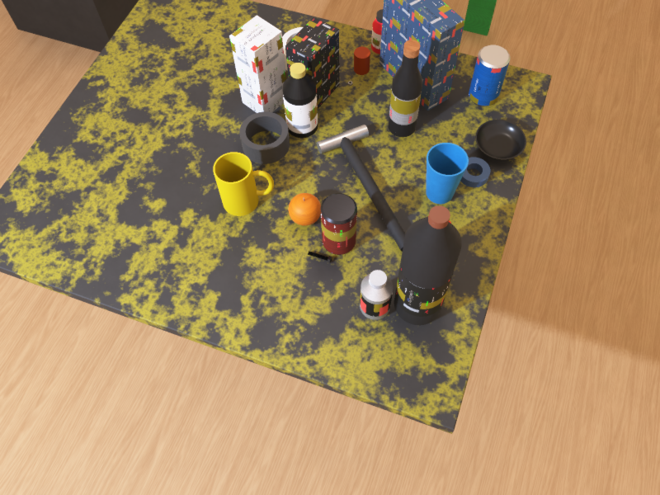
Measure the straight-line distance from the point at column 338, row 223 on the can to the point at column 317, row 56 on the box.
~376 millimetres
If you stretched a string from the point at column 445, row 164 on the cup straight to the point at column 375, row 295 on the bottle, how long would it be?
~337 millimetres
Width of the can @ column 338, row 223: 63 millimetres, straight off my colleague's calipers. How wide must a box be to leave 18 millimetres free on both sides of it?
99 millimetres
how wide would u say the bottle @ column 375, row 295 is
~53 millimetres
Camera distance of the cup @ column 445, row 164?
~1303 millimetres
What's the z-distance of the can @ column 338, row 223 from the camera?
~1166 millimetres
